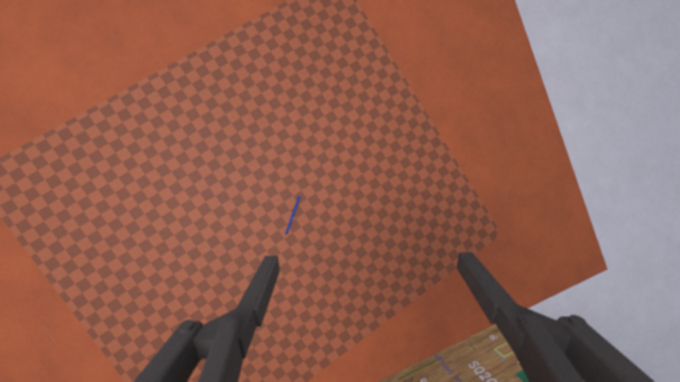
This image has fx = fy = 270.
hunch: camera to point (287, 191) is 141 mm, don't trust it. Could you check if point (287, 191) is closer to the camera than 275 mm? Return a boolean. false
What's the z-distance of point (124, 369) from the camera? ~315 mm
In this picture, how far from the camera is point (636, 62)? ~1158 mm
